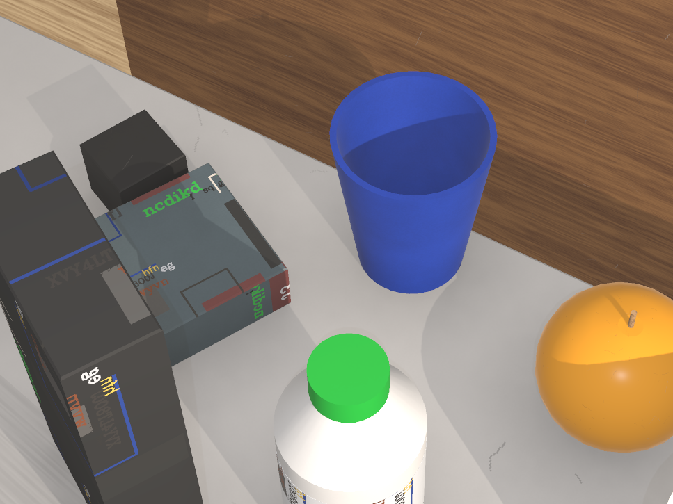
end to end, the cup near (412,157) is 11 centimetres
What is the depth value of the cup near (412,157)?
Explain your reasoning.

Actual span ≈ 11.0 cm (given)
Opposite edges: (397, 72), (449, 280)
Apparent span = √((449 − 397)² + (280 − 72)²) = 214 px
Focal length ≈ 1470 px
Distance = focal length × actual span / apparent span = 1470 × 11.0 / 214 = 75.6 cm
